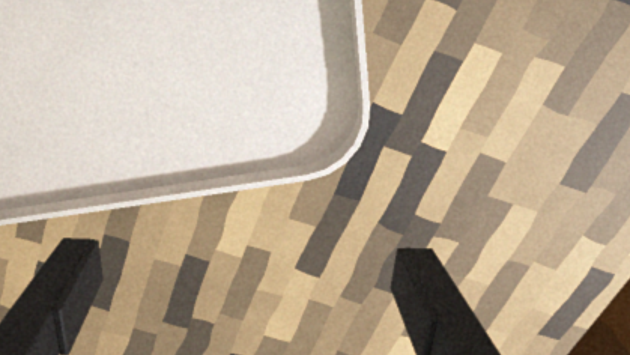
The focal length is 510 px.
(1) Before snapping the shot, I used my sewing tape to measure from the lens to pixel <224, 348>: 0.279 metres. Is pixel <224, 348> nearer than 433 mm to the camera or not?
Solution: yes
